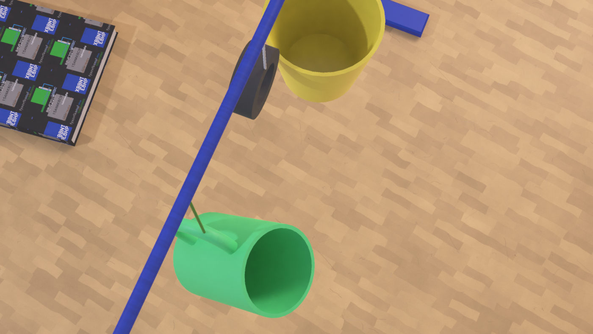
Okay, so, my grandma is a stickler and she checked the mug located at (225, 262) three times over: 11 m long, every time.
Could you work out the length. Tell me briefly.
Roughly 11cm. The 11 m figure must have the wrong number or unit.
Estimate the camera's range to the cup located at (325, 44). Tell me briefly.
It's roughly 66.2cm from the lens.
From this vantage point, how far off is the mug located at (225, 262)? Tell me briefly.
Roughly 55.6cm.
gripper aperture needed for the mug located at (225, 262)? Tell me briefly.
6.5cm
